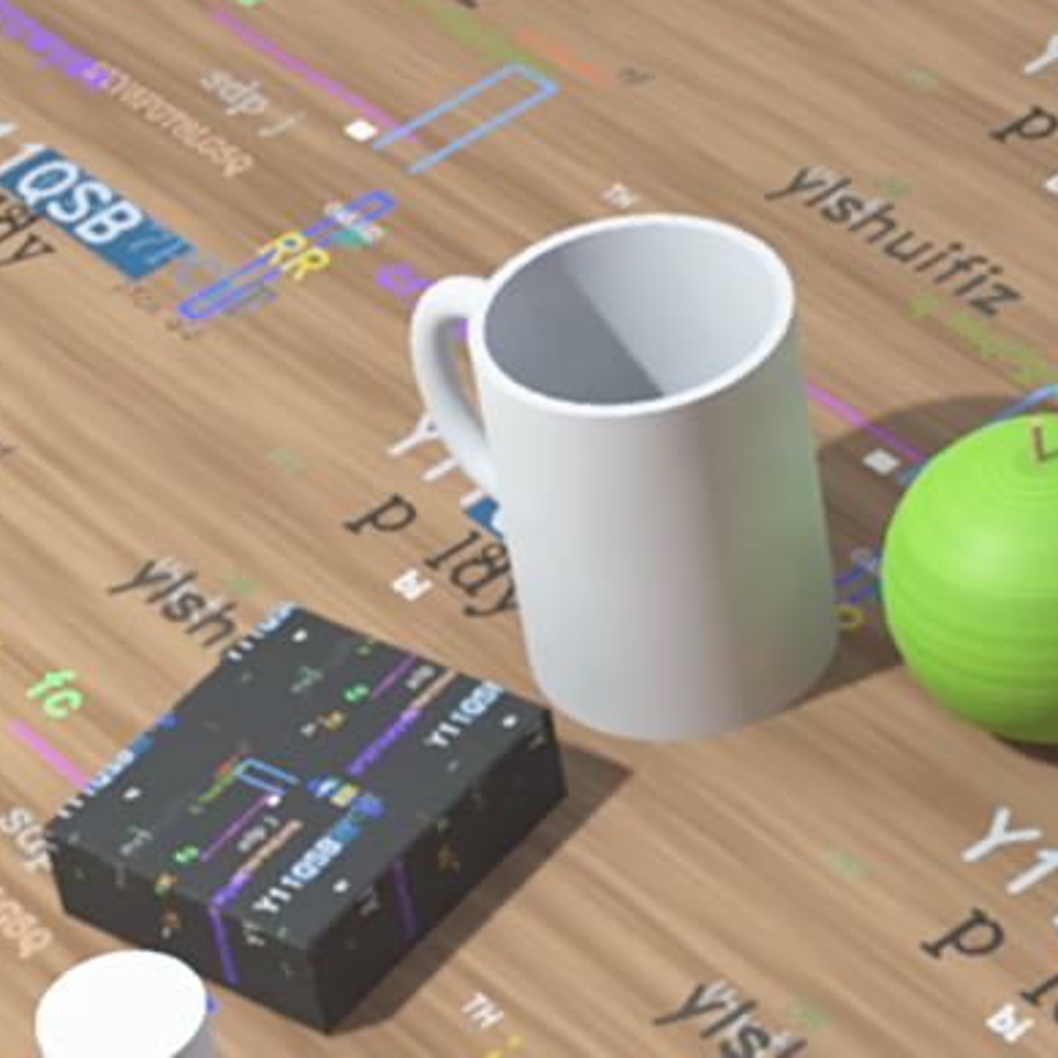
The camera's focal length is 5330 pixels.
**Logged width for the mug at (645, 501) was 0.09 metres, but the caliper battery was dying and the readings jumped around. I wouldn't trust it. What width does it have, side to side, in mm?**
70mm

